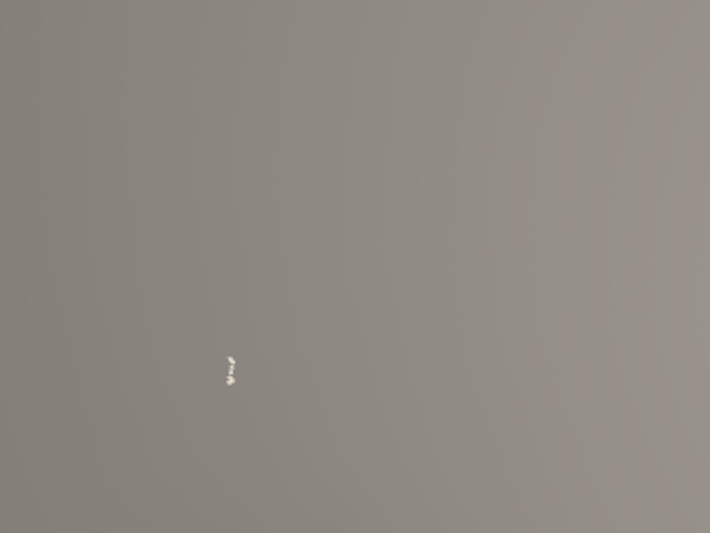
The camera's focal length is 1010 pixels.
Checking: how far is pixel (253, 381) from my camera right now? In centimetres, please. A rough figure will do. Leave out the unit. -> 20
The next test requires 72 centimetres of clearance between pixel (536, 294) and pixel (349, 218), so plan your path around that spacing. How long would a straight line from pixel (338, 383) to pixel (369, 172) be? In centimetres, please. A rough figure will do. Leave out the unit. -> 4
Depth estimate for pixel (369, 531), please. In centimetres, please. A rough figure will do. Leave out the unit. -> 21
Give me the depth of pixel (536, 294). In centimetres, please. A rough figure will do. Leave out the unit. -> 19
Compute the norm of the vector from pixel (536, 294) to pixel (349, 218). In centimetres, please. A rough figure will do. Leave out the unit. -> 4
